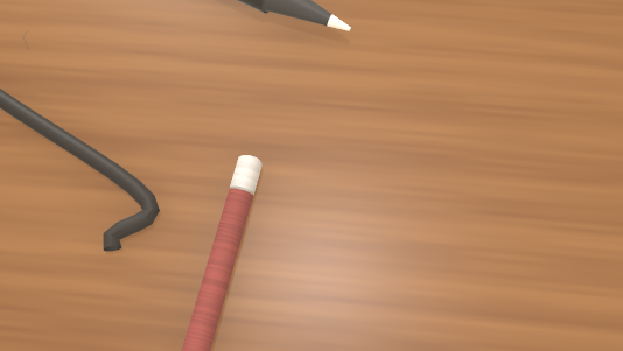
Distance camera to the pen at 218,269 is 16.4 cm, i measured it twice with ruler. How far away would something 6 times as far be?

98.4 cm

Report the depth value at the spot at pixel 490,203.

17.6 cm

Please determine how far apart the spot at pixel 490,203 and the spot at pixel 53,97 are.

13.4 cm

